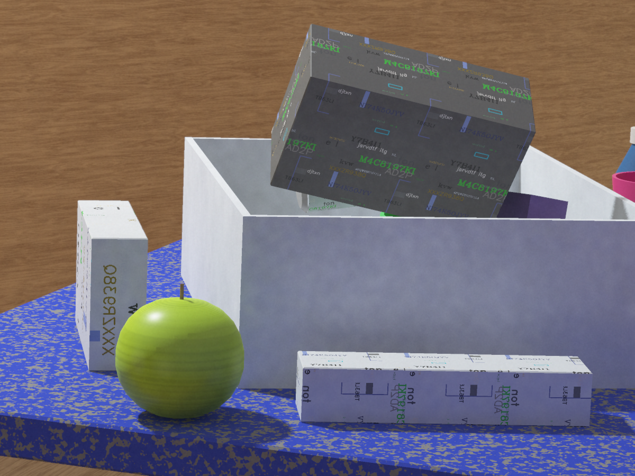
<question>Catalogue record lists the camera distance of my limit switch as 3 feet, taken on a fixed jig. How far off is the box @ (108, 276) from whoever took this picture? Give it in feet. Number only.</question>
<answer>5</answer>
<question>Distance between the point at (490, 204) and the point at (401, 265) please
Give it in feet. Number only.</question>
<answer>0.5</answer>
